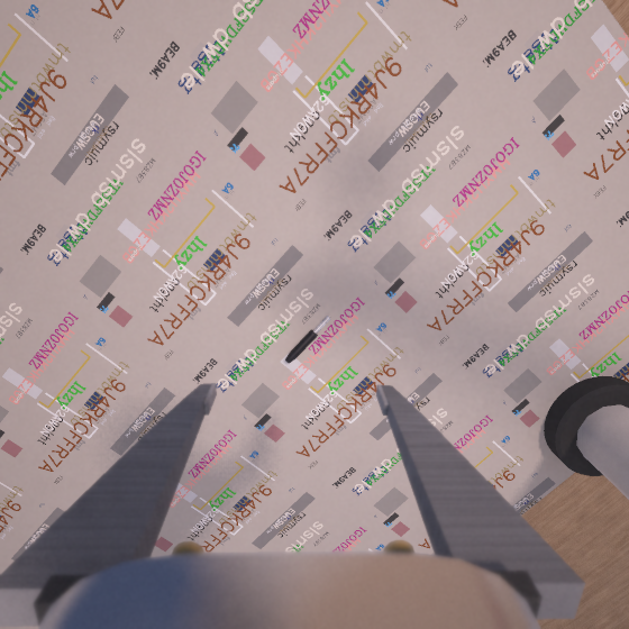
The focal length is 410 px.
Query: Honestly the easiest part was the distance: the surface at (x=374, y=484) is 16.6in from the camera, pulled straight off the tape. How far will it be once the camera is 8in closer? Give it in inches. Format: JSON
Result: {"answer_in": 8.6}
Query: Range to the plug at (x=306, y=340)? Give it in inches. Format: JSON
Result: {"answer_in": 14.4}
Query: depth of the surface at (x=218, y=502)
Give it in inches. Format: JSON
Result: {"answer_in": 16.6}
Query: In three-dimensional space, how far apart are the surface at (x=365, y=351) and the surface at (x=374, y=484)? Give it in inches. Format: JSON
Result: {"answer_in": 5.8}
